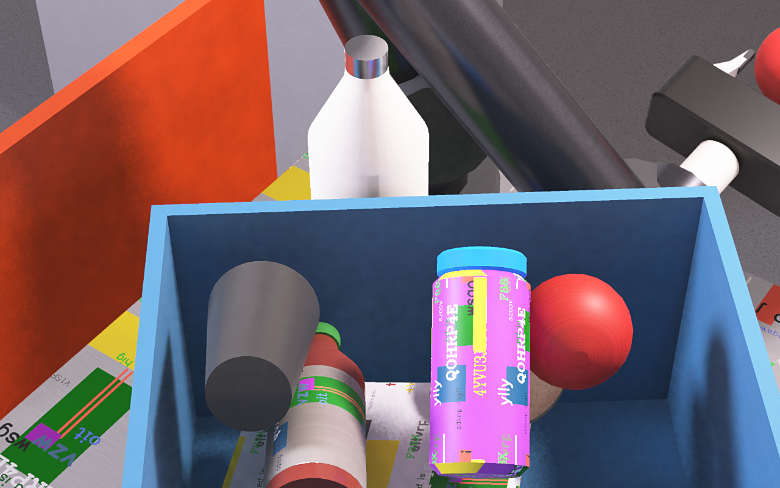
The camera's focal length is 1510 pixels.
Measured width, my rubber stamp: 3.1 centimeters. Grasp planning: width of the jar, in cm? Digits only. 6.2
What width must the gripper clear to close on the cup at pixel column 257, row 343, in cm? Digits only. 6.7
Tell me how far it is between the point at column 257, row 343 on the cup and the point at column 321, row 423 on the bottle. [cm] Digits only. 7.6
